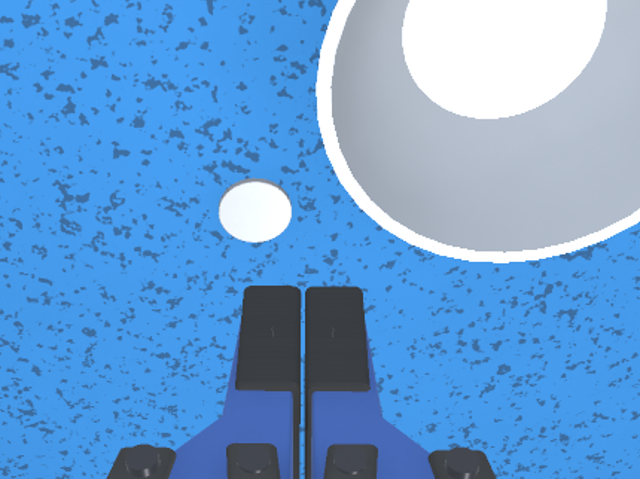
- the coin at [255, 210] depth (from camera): 23.4 cm.
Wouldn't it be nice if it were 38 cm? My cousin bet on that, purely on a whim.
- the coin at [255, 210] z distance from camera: 23.4 cm.
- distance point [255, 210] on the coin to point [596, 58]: 9.3 cm.
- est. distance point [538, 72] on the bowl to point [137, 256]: 11.7 cm.
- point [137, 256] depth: 24.2 cm.
